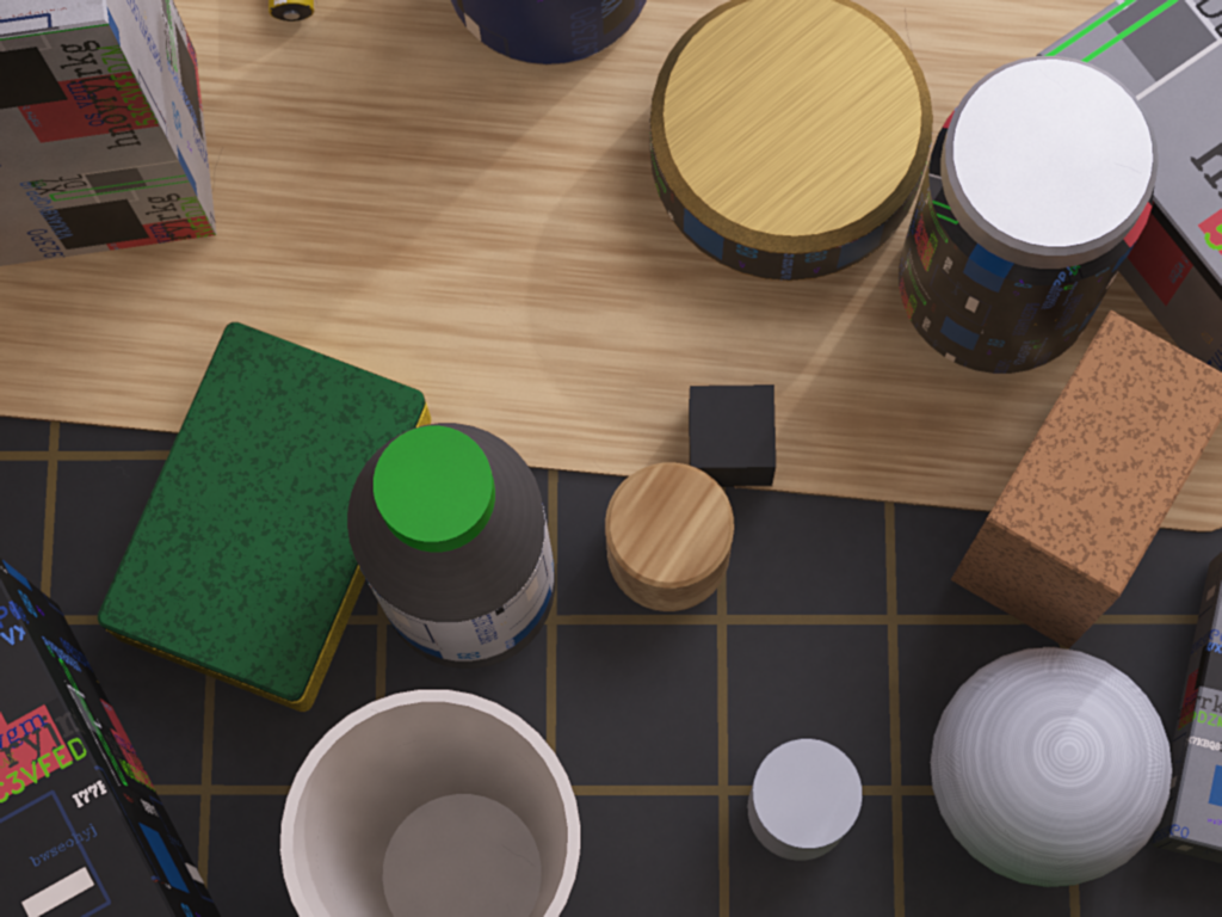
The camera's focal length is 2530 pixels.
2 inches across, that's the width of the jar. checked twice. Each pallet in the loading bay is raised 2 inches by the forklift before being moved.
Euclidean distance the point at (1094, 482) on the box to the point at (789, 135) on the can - 5 inches
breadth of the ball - 2 inches
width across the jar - 2 inches
